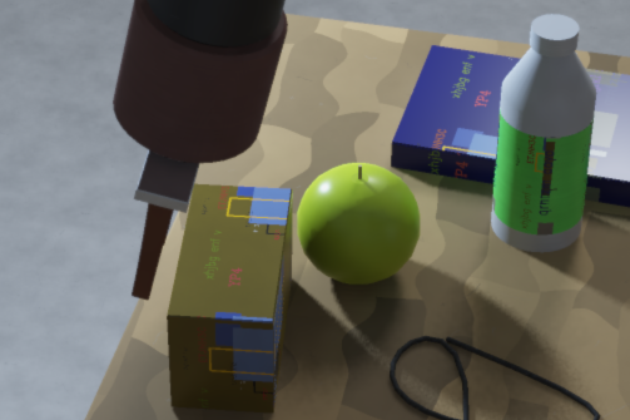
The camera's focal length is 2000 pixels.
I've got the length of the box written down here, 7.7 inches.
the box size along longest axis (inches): 7.7
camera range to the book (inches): 75.2
